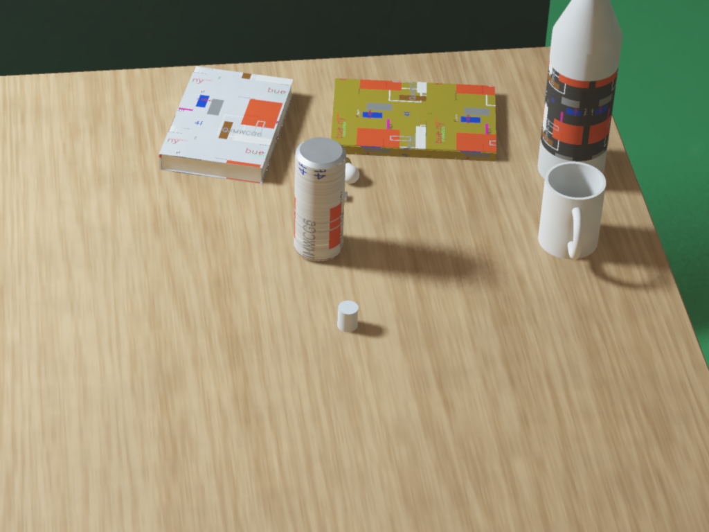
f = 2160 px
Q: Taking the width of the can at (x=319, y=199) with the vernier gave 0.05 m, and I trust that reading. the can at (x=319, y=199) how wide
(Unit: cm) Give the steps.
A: Actual span ≈ 5.0 cm (as stated)
Answer: 5.0 cm
